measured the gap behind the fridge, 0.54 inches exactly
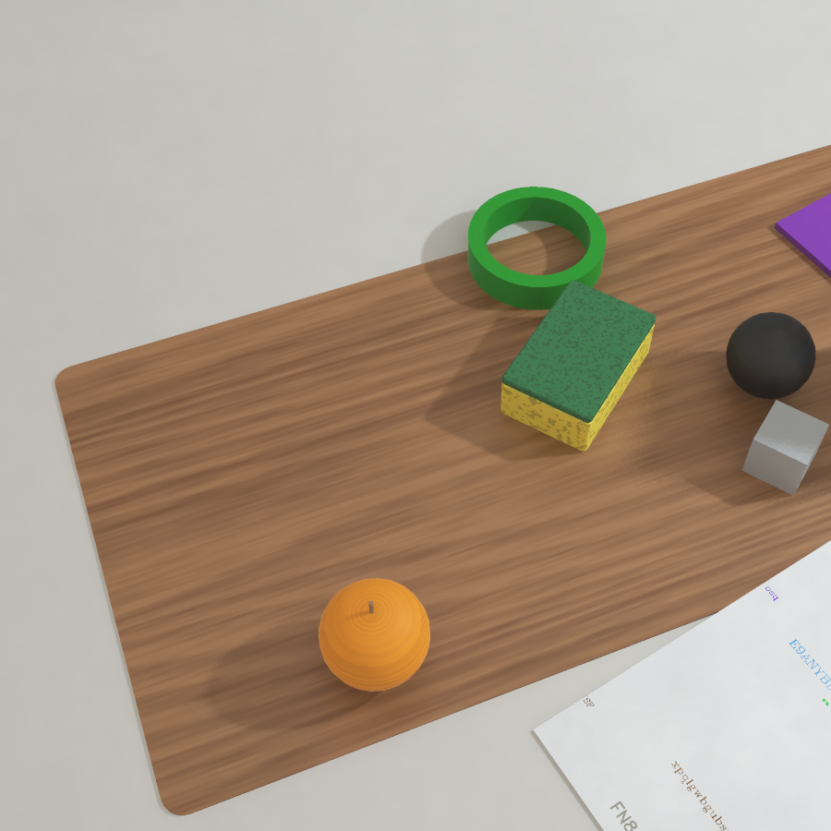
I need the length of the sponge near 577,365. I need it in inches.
That's around 4.1 inches.

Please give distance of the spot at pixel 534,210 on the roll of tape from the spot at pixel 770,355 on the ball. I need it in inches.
8.7 inches

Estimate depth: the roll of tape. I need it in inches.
Its depth is about 34.4 inches.

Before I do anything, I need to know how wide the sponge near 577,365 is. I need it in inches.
The sponge near 577,365: about 2.7 inches.

